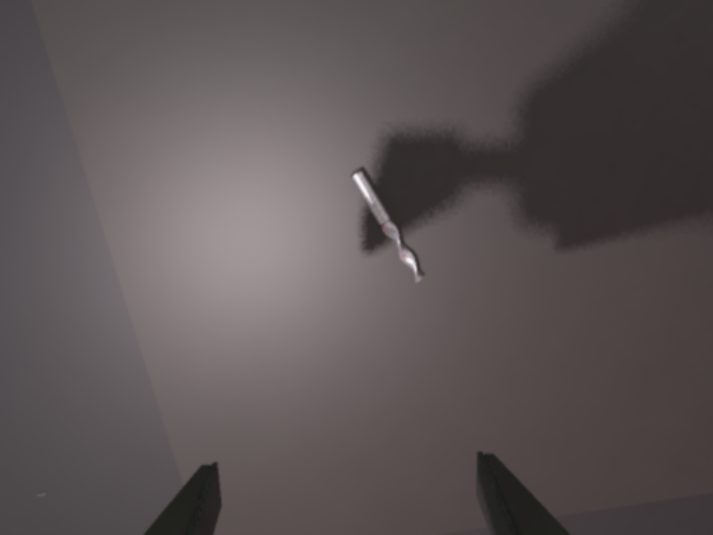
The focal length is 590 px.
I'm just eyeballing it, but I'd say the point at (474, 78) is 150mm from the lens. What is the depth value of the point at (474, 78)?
275mm
